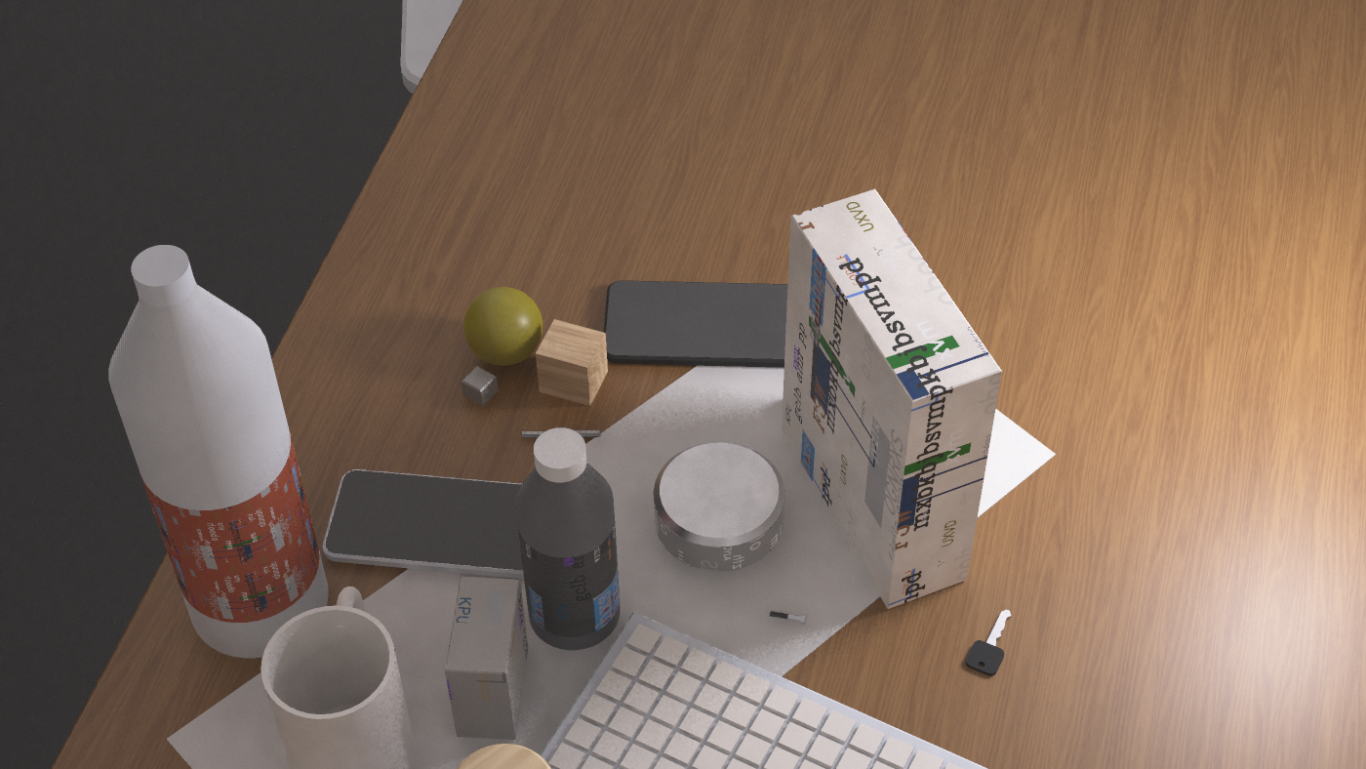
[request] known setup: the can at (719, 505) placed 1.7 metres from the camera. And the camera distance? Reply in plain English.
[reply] Measured from the camera, the can at (719, 505) is 1.7 metres away.
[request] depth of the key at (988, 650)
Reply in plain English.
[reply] The depth of the key at (988, 650) is 1.66 metres.
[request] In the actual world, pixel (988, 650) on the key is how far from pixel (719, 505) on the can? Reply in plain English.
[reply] The distance from pixel (988, 650) on the key to pixel (719, 505) on the can is 0.25 metres.
